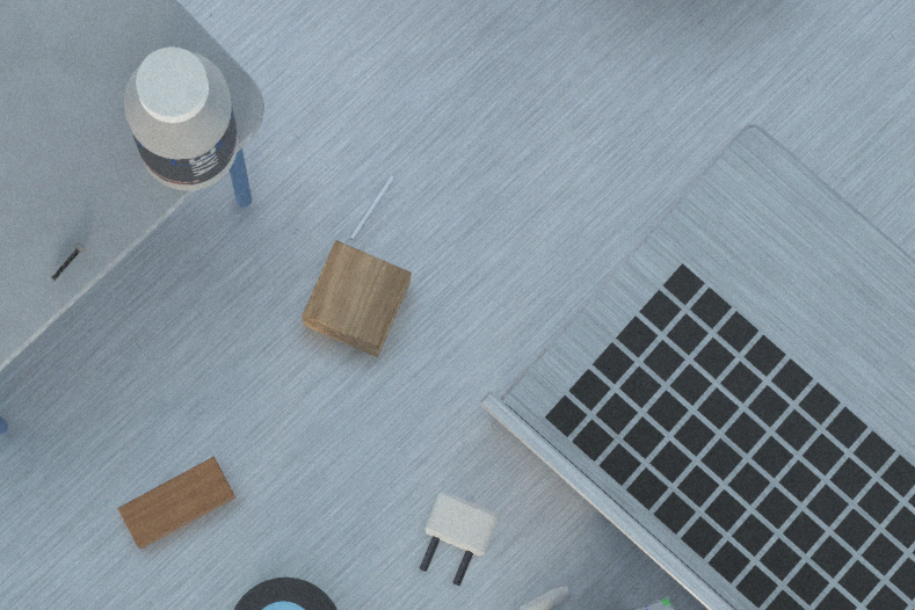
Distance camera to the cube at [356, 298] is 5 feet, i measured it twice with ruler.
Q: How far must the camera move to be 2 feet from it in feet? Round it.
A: Going by the figure you gave, it's 3 feet.
